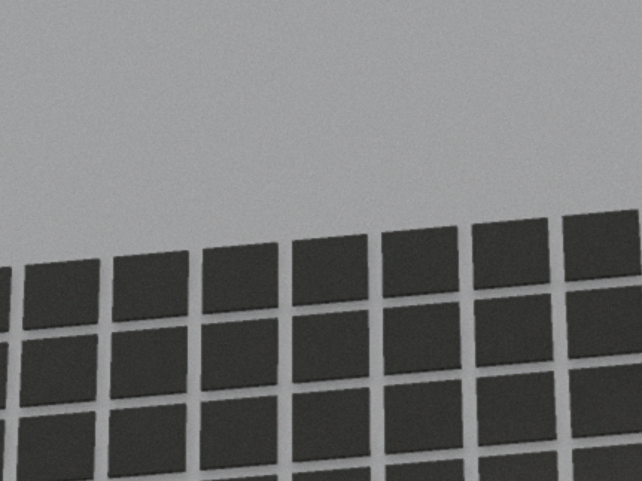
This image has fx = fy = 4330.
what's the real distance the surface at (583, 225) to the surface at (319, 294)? 5.7 cm
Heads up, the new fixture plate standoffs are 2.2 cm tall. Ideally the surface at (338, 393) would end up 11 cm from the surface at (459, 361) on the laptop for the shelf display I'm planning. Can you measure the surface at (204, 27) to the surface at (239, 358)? 8.8 cm
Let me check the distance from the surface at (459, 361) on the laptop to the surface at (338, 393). 2.6 cm
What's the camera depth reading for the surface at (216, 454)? 88.1 cm
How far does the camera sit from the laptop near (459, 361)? 88.5 cm
